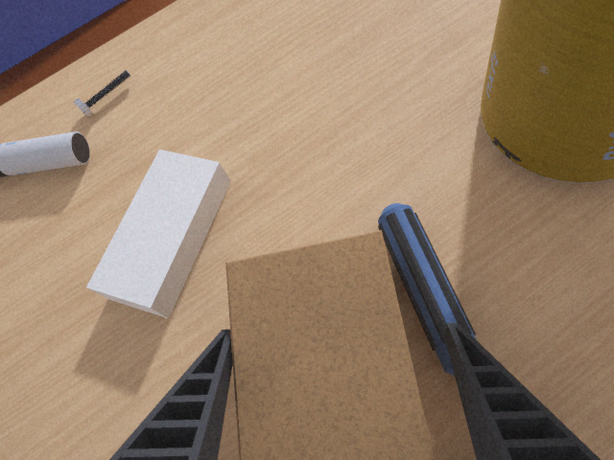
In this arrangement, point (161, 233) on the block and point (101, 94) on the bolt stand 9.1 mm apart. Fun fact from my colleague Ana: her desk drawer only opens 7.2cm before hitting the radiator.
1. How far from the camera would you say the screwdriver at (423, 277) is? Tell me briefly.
Maybe 15.8cm.
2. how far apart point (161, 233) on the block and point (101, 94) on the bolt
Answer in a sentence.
It looks closer to 9.1cm, so I'd double-check that 9.1 mm.
